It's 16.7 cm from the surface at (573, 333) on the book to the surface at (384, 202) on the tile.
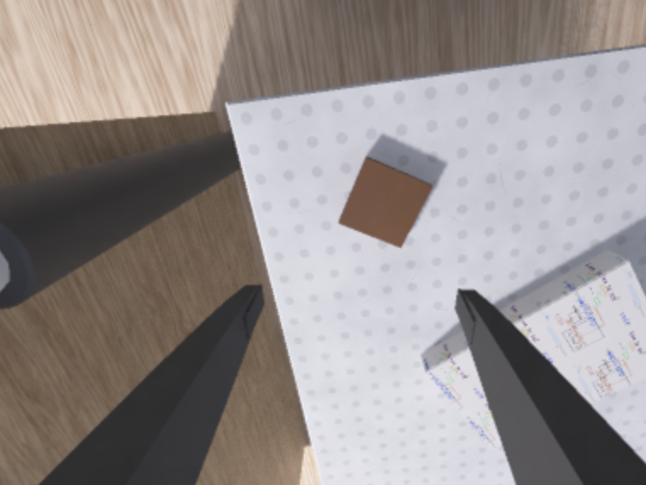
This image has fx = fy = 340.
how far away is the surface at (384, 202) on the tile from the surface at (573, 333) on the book 16.7 cm
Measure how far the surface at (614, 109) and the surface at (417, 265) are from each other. 15.1 cm
